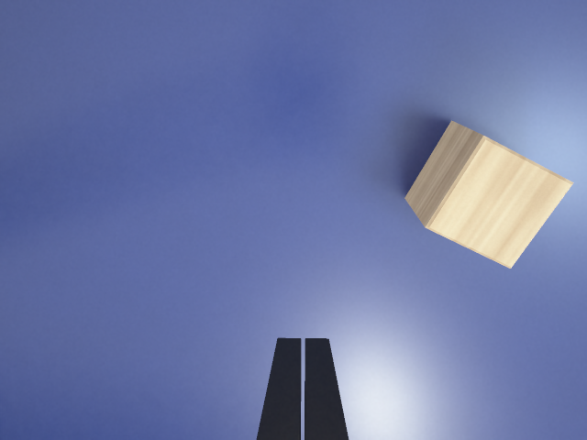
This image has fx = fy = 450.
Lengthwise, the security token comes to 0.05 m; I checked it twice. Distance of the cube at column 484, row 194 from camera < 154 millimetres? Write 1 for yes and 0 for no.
0
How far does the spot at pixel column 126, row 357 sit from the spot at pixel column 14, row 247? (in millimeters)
96 millimetres
